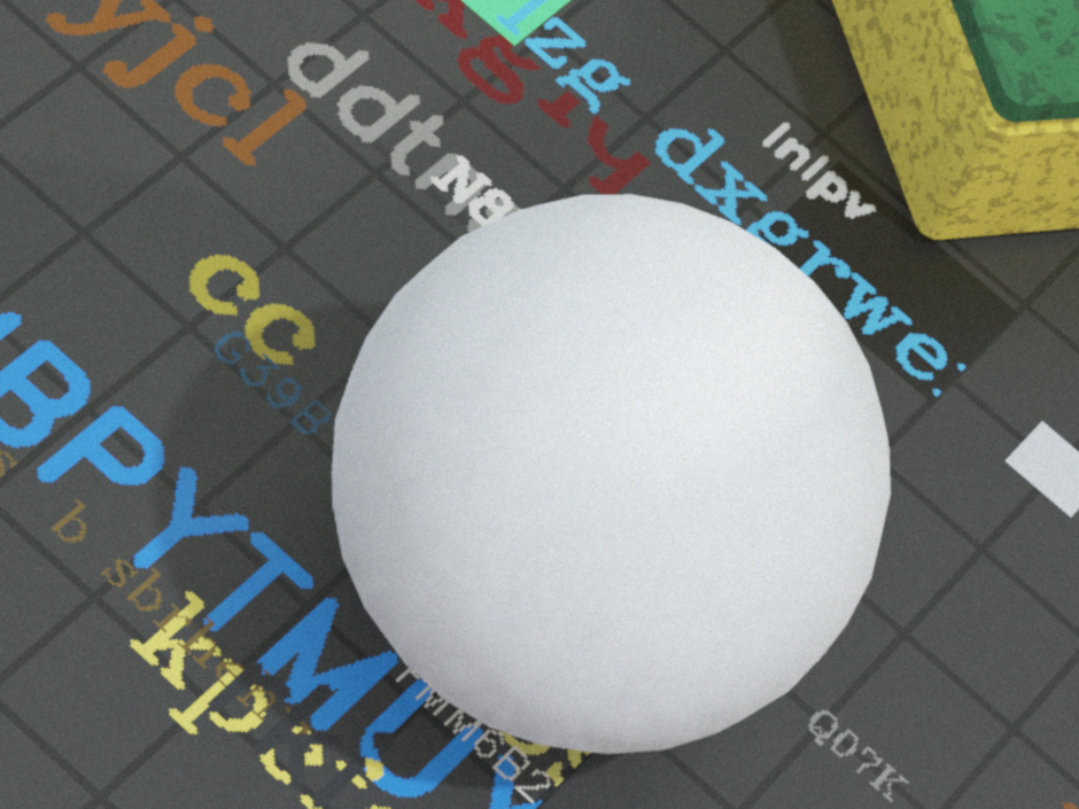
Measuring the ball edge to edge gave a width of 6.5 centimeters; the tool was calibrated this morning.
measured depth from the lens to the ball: 37.9 centimeters
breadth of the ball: 6.5 centimeters
